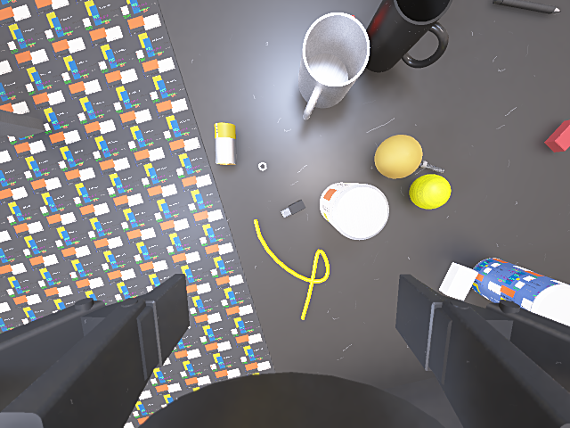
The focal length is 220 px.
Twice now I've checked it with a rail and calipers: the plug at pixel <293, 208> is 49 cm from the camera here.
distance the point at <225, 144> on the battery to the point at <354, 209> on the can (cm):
28.5
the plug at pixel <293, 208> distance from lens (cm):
49
